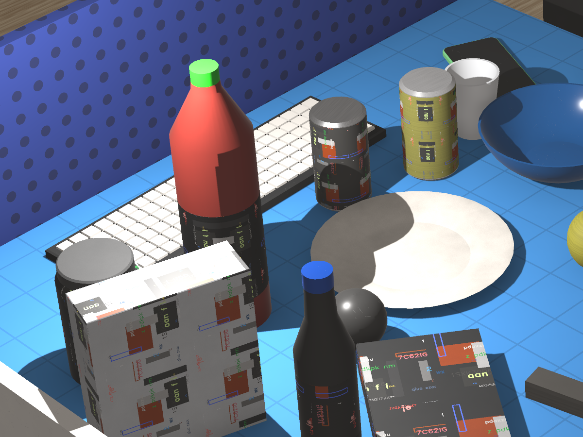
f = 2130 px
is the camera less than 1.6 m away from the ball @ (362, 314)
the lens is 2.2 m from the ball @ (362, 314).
Nope

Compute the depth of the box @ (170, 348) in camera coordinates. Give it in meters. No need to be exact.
2.1 m

